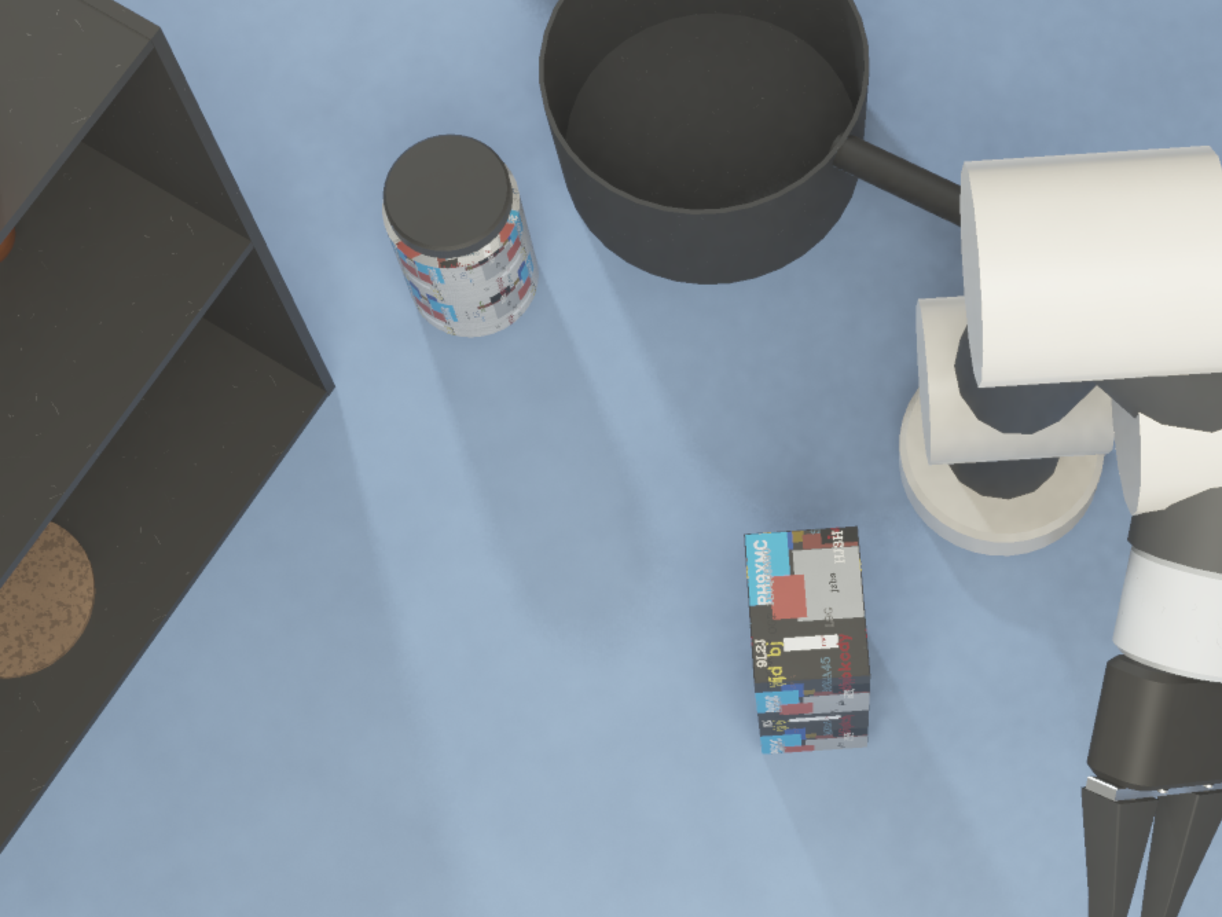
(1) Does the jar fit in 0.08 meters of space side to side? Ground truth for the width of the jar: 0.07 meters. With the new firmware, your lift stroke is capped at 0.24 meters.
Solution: yes
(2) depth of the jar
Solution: 1.39 meters
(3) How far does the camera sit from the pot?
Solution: 1.54 meters
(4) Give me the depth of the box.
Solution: 1.27 meters
